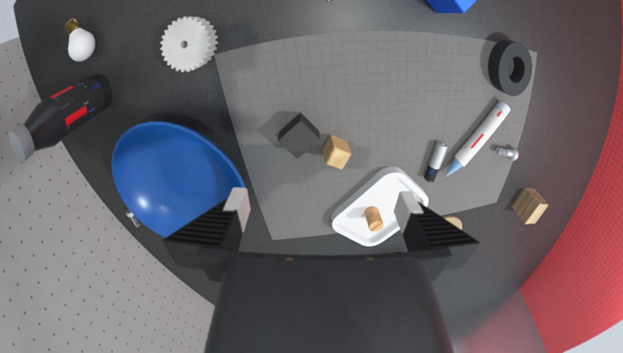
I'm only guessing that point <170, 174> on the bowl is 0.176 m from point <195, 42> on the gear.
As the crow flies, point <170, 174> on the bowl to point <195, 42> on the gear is 0.162 m.
